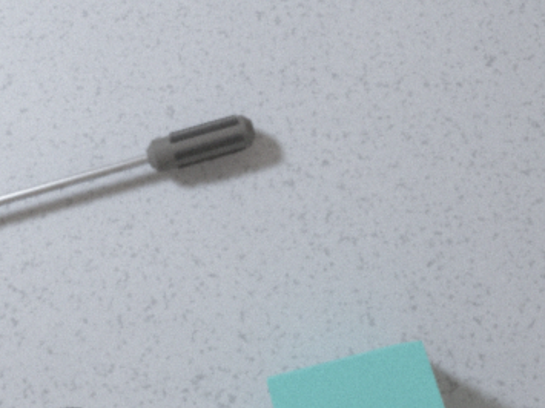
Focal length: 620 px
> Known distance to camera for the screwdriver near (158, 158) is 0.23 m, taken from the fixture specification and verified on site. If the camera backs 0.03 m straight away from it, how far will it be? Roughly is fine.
Going by the figure you gave, it's 0.26 m.
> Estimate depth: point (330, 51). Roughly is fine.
It's 0.25 m away.
